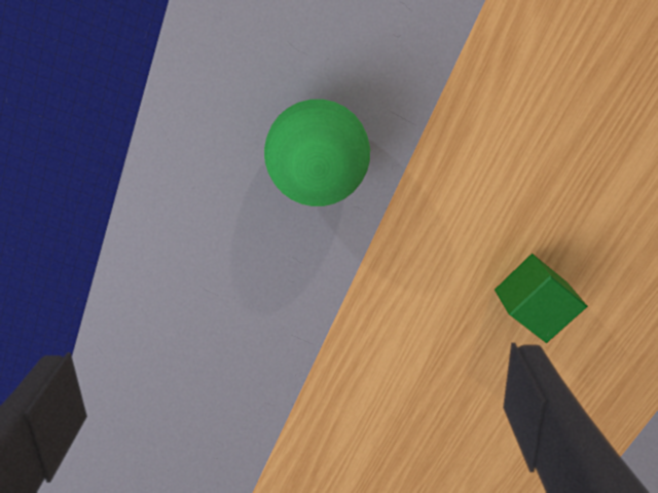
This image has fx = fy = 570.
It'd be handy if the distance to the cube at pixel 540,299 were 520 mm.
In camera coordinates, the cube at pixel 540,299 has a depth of 339 mm.
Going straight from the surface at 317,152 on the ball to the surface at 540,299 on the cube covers 164 mm.
